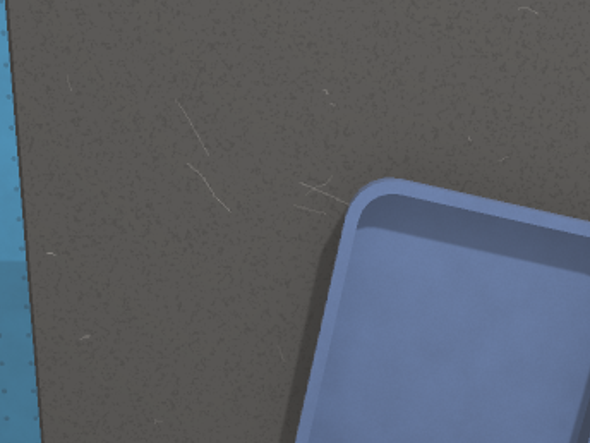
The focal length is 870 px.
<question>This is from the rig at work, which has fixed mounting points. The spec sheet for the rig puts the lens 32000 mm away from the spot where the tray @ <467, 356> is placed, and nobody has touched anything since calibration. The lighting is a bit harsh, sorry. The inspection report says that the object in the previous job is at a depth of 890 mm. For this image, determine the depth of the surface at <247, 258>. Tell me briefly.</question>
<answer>Looks like 325 mm.</answer>
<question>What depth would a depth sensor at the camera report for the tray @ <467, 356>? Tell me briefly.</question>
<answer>It looks closer to 322 mm, so I'd double-check that 32000 mm.</answer>
